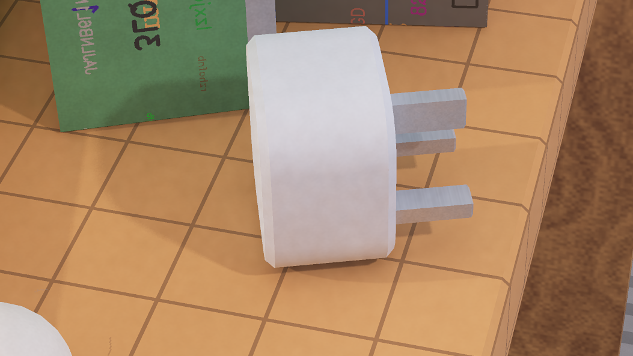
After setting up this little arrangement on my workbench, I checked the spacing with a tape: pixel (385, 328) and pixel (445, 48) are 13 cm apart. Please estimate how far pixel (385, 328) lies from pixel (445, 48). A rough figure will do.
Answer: 13 cm
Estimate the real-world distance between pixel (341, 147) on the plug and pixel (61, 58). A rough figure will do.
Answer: 11 cm
